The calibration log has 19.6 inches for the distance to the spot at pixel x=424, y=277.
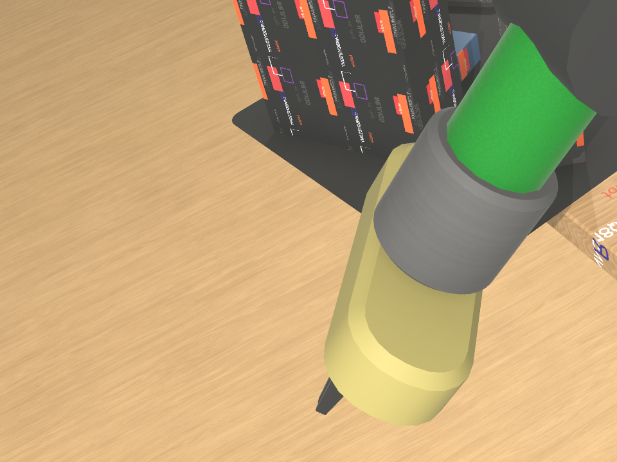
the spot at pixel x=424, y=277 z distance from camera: 19.6 inches
